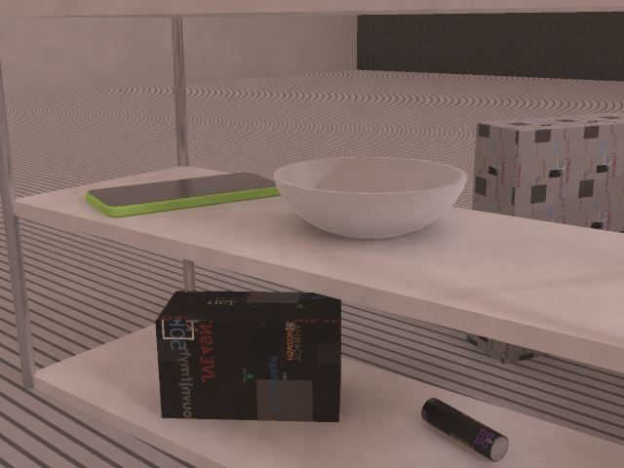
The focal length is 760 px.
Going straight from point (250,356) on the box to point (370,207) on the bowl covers 163 millimetres.
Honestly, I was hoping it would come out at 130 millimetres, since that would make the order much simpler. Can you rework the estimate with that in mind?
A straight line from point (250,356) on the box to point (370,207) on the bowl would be 163 millimetres long.
